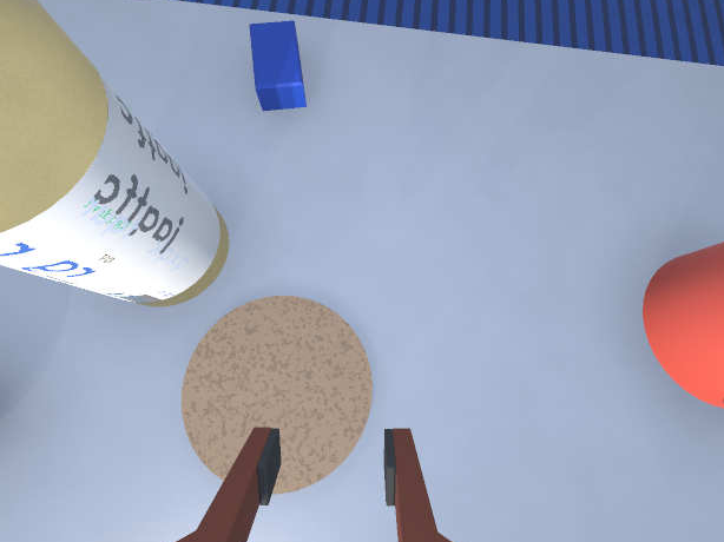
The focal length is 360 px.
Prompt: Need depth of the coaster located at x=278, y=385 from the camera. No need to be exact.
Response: ~18 cm

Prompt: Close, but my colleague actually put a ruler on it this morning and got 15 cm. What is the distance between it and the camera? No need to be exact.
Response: 15 cm

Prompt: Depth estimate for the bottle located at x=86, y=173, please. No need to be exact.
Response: ~8 cm

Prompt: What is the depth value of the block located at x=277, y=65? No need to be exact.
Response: ~17 cm

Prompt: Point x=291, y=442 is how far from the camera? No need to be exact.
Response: ~14 cm

